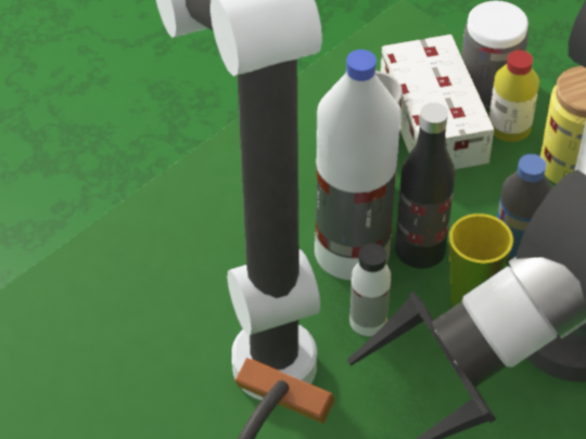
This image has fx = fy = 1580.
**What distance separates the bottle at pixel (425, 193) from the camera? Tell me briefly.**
Maybe 1.73 m.

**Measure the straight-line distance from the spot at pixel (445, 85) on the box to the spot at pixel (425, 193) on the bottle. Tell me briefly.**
Straight line: 0.25 m.

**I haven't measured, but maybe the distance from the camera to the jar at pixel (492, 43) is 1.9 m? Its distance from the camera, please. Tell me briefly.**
Estimated at 1.91 m.

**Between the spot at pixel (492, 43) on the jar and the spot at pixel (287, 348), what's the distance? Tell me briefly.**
roughly 0.49 m

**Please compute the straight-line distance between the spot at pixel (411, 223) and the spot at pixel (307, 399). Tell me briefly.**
0.38 m or so.

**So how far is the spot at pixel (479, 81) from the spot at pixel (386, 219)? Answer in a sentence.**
My estimate is 0.29 m.

